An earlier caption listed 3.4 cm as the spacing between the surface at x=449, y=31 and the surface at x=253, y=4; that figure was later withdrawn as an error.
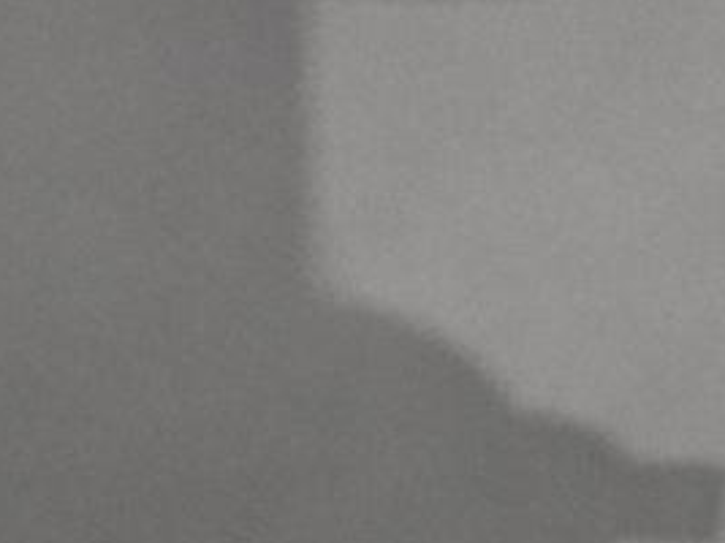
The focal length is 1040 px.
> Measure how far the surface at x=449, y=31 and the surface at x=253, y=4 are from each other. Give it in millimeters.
28
